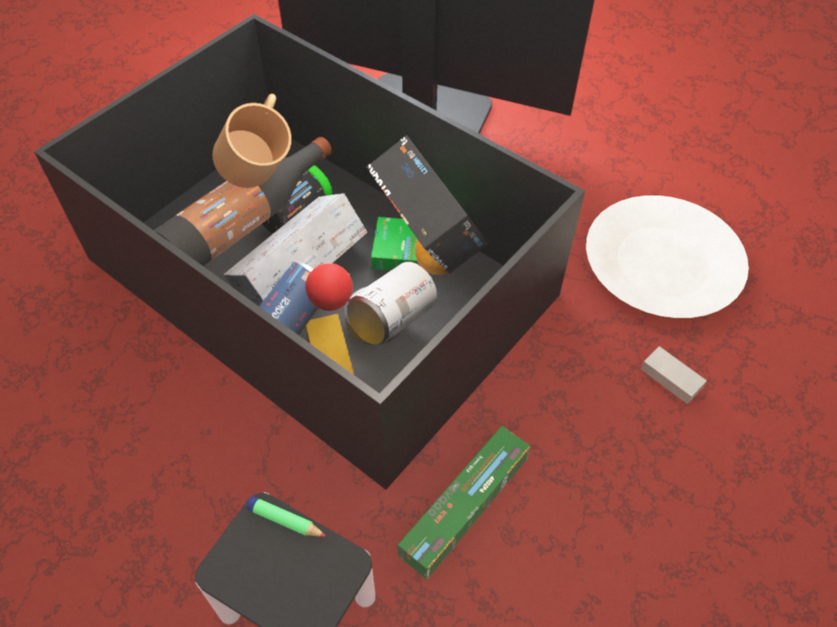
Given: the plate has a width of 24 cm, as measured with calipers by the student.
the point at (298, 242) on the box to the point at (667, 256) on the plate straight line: 56.4 cm
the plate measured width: 24 cm
